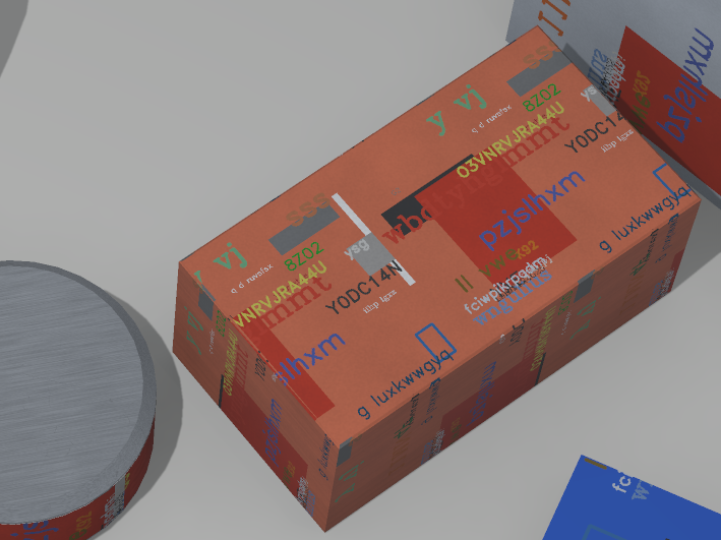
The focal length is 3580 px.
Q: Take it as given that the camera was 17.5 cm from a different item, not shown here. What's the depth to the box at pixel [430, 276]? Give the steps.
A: Actual size ≈ 9.2 cm
Edges: (349, 150), (520, 395)
Size in the image = sqrt((520 - 349)^2 + (395 - 150)^2) = 299 px
Distance from the camera = focal length * actual size / size in the image = 3580 * 9.2 / 299 = 110.2 cm
